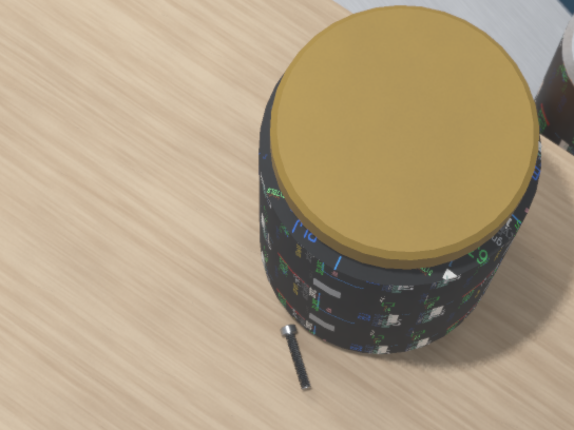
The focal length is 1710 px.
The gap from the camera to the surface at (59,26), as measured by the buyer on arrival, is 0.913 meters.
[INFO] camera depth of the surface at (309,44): 0.719 meters.
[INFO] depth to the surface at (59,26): 0.913 meters.
